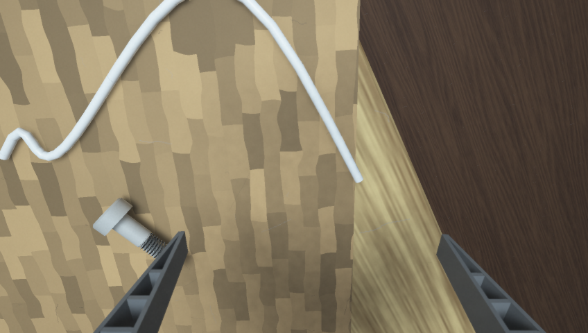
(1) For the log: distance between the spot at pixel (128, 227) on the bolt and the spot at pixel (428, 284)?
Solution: 20.3 cm.
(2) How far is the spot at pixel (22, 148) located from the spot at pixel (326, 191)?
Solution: 18.3 cm.
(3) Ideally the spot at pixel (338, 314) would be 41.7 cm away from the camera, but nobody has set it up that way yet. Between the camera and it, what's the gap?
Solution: 24.9 cm.
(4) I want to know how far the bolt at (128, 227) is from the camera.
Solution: 20.2 cm.
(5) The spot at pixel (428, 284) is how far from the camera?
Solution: 23.8 cm.
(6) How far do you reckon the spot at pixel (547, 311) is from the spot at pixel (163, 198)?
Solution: 178.8 cm.
